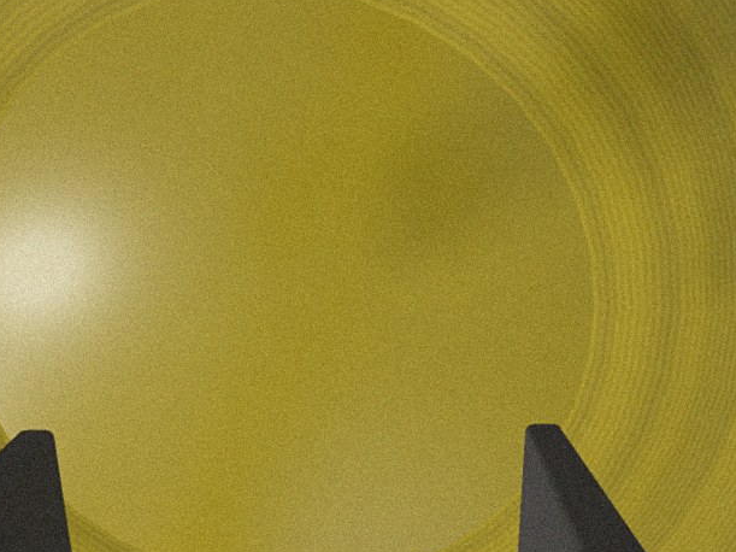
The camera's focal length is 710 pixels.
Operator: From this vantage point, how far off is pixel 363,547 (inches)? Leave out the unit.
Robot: 7.2
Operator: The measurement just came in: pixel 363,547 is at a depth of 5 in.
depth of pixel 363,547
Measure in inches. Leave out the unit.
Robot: 5
